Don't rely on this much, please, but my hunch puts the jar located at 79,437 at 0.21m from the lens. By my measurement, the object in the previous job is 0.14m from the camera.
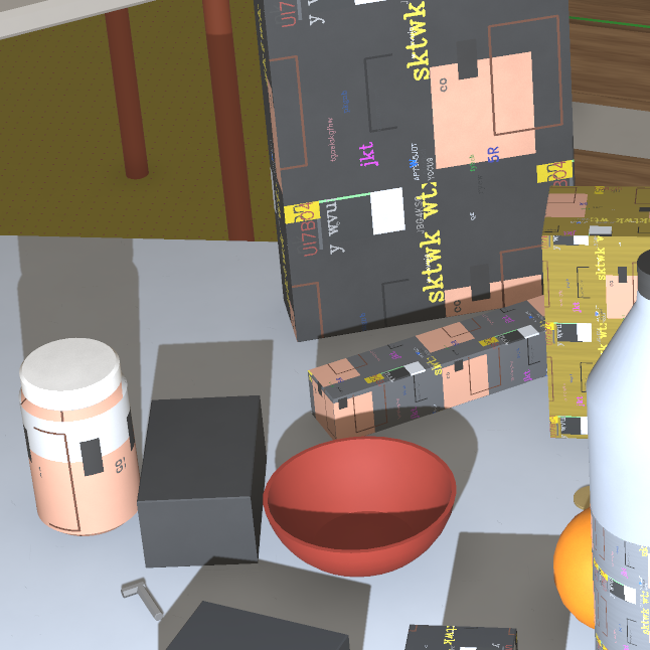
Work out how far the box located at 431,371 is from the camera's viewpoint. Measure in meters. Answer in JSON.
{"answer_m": 1.97}
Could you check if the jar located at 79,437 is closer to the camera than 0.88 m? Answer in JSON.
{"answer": false}
